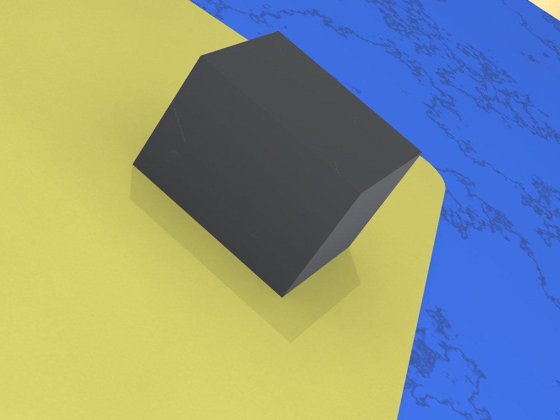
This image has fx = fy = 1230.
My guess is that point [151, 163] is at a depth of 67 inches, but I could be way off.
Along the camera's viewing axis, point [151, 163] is 13.2 inches out.
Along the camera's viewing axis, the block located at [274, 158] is 12.5 inches out.
